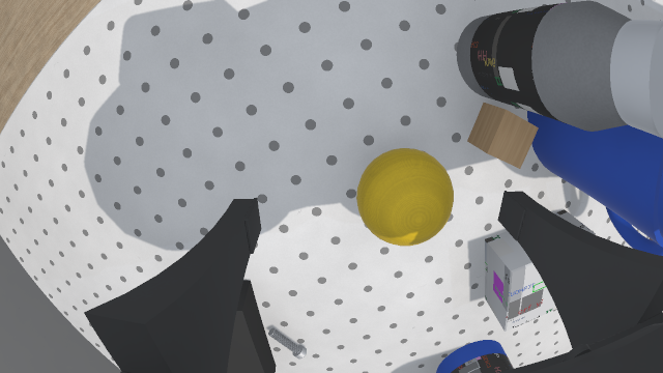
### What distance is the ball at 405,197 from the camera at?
117 millimetres

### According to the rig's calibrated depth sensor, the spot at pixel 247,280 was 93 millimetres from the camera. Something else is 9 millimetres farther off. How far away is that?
102 millimetres

